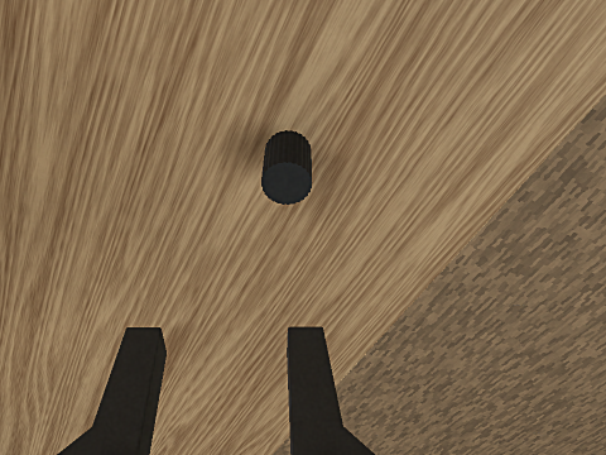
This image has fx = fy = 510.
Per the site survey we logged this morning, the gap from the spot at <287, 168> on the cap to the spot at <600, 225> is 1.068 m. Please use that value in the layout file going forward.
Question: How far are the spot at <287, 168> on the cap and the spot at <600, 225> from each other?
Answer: 1.068 m

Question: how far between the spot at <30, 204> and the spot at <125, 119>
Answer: About 0.061 m

